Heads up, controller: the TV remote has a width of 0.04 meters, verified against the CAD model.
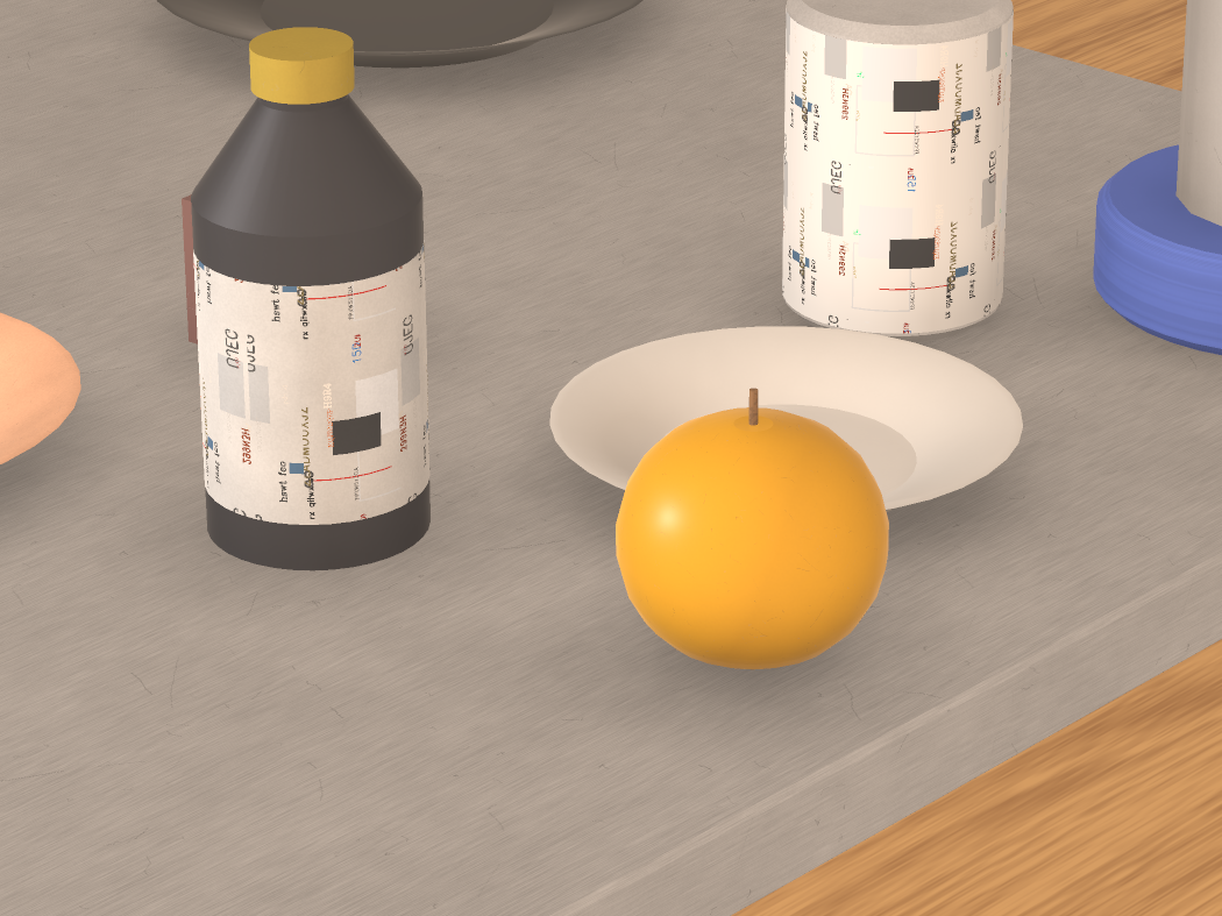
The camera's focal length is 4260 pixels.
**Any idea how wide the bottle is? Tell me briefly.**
About 0.07 meters across.

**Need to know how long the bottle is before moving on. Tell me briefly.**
Around 0.16 meters, longest side.

